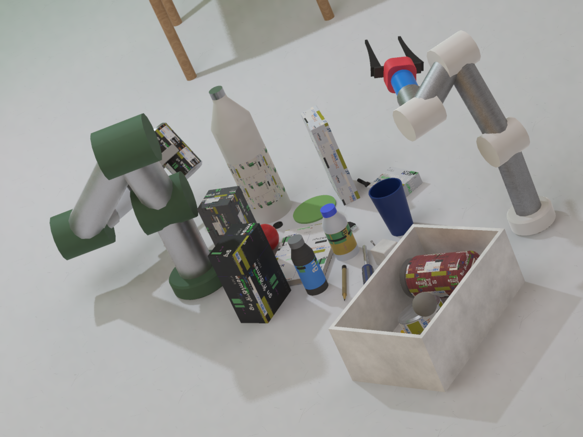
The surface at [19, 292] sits 12.6 feet from the camera.
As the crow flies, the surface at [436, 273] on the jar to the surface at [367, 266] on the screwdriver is 0.9 feet.
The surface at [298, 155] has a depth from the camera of 12.7 feet.
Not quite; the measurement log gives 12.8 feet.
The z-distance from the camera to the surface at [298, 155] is 12.8 feet.
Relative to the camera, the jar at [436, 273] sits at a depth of 10.2 feet.
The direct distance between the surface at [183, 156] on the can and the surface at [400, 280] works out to 2.5 feet.
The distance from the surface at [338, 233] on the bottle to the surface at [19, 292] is 2.7 feet.
